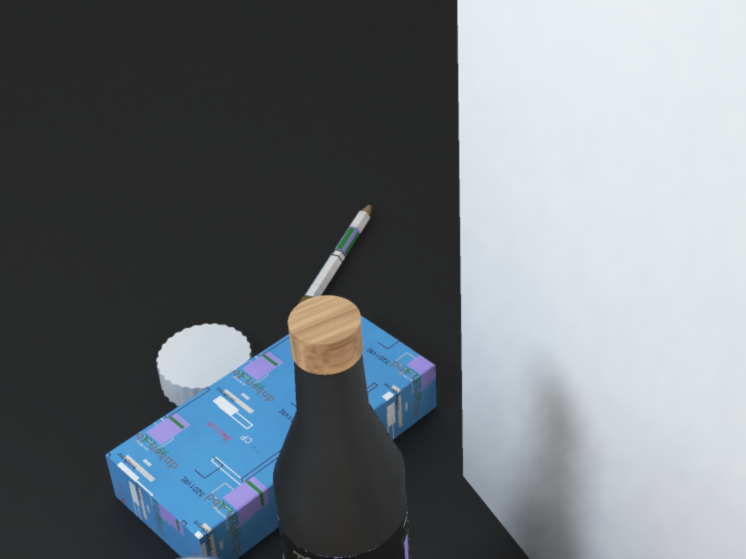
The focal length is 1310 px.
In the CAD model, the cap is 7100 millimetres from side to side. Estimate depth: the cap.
826 millimetres
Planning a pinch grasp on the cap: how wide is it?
About 59 millimetres, going by the photo. Is 7100 millimetres a typo?
